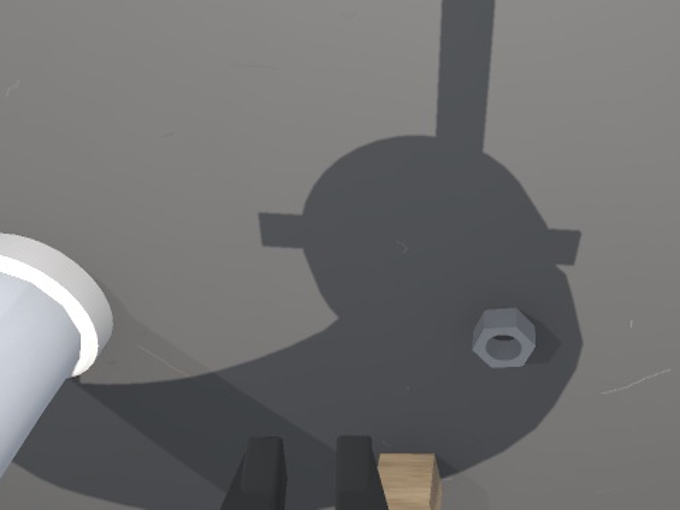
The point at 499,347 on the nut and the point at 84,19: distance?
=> About 233 millimetres, straight-line.
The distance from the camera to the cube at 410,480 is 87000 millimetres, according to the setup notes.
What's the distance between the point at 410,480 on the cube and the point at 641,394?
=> Approximately 135 millimetres.
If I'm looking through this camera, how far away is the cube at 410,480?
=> It looks closer to 381 millimetres, so I'd double-check that 87000 millimetres.
